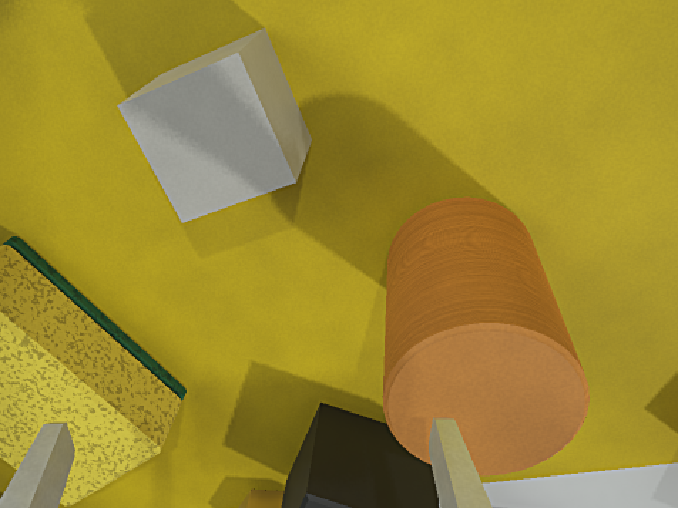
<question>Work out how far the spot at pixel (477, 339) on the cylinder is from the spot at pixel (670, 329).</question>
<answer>Approx. 119 millimeters</answer>
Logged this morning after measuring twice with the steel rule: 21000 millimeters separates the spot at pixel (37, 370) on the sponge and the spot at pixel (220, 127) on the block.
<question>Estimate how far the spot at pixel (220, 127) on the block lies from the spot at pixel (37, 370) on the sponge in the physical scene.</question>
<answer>I think there's been a mix-up: it looks like 116 millimeters, not 21000 millimeters.</answer>
